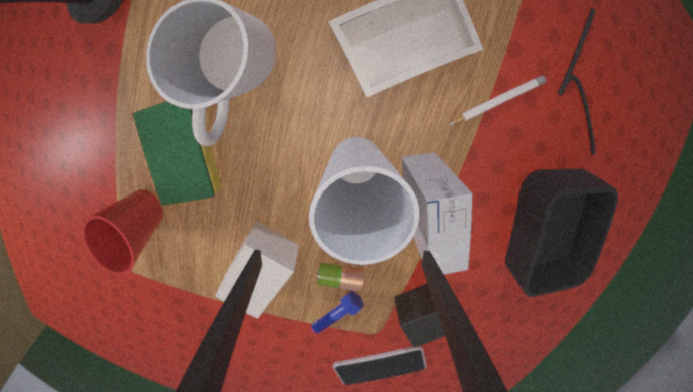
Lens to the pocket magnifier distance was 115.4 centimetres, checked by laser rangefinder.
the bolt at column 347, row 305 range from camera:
34.2 centimetres.
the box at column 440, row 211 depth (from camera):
20.5 centimetres.
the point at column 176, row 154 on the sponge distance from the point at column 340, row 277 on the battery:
21.2 centimetres.
